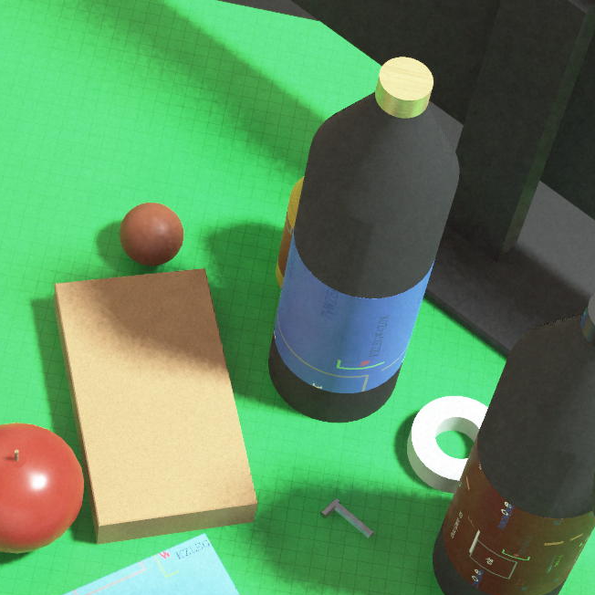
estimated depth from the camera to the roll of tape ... 1340 mm
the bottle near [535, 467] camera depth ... 1125 mm
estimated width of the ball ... 42 mm
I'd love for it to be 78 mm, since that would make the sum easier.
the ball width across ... 42 mm
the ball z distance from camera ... 1339 mm
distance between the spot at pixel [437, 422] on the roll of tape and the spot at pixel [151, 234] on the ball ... 227 mm
